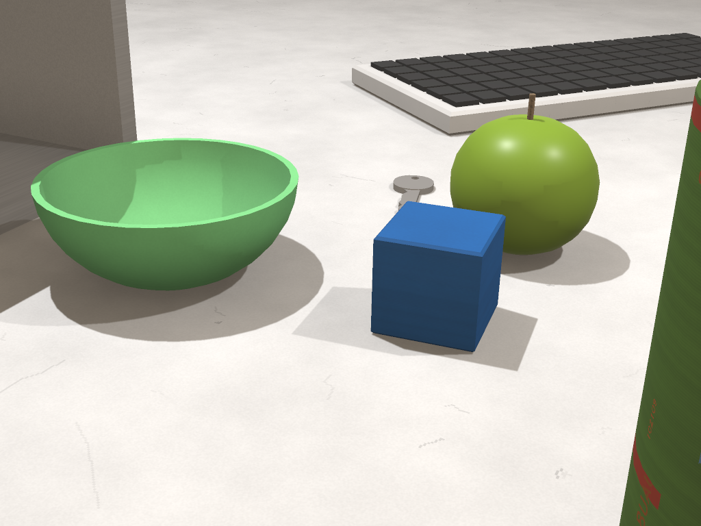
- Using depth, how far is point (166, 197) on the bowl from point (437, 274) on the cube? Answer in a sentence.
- Going straight from point (166, 197) on the bowl to point (437, 274) on the cube covers 5.8 inches.
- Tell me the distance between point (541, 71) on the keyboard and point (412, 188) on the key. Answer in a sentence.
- The direct distance between point (541, 71) on the keyboard and point (412, 188) on the key works out to 8.4 inches.
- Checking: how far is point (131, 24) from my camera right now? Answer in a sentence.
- The camera sees point (131, 24) at a depth of 32.6 inches.
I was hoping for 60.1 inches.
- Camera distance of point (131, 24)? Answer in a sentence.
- In camera coordinates, point (131, 24) has a depth of 32.6 inches.
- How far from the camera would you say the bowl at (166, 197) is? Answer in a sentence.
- The scene depth at the bowl at (166, 197) is 15.8 inches.
